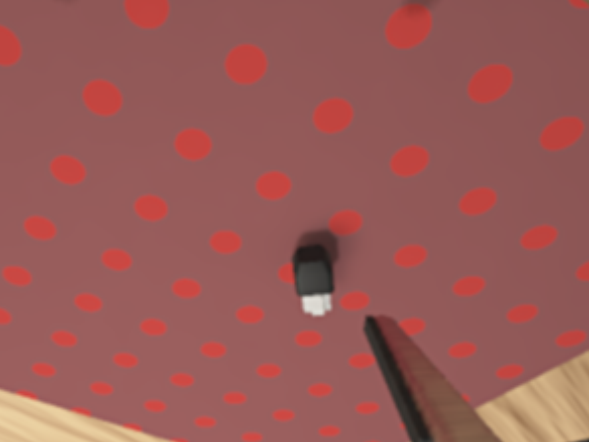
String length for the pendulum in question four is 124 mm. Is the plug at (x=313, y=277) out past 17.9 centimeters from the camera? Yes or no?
yes
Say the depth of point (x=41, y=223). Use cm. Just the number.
19.9
